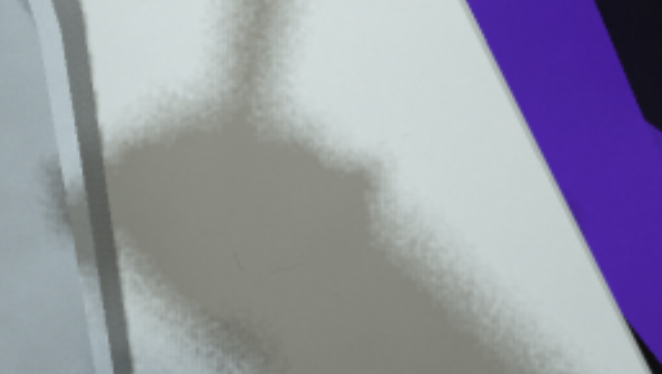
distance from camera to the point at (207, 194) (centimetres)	23.4
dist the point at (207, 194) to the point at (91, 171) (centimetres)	3.8
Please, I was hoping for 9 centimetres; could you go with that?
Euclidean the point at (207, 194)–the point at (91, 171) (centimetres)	3.8
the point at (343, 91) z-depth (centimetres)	22.4
